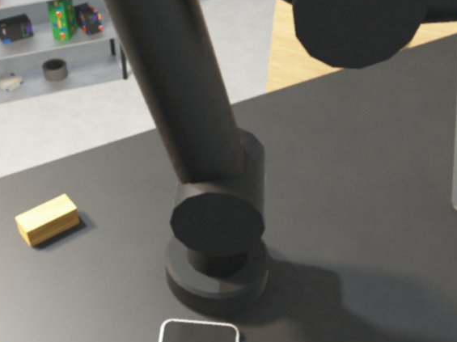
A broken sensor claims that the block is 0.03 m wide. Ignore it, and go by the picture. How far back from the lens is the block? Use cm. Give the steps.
Real size ≈ 3.6 cm
Edge pixels: (41, 205), (55, 233)
Apparent size = √((55 - 41)² + (233 - 205)²) = 31 px
Focal length ≈ 580 px
Depth = focal length × real size / apparent size = 580 × 3.6 / 31 = 67.4 cm
